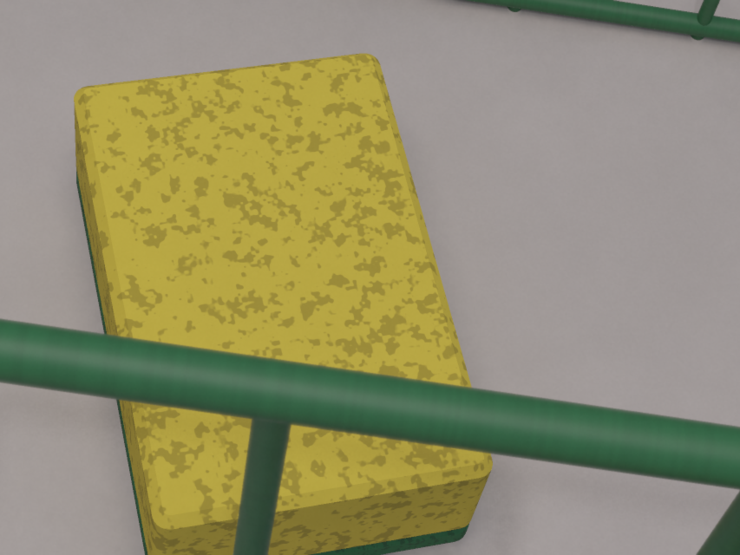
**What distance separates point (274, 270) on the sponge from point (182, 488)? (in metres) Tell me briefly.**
About 0.051 meters.

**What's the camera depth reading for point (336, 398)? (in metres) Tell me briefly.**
About 0.165 meters from the camera.

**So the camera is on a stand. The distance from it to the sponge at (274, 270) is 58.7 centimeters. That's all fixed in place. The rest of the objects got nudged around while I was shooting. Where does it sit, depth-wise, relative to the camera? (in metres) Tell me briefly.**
Based on your figure, 0.587 meters.

